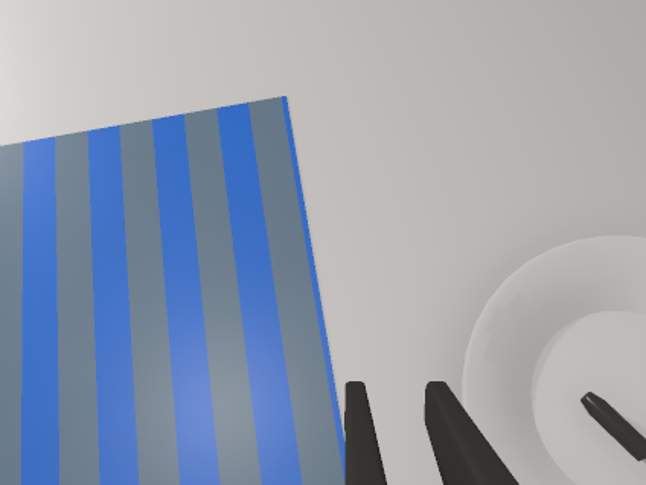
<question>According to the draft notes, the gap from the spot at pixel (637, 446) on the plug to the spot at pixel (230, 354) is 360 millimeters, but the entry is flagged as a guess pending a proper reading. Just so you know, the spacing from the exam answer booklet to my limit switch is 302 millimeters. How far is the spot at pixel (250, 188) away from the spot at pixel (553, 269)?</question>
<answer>175 millimeters.</answer>
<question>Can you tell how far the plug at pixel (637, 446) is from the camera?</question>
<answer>267 millimeters.</answer>
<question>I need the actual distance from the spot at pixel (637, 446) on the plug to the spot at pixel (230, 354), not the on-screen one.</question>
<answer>205 millimeters.</answer>
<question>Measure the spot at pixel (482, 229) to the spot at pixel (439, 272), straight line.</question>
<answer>36 millimeters.</answer>
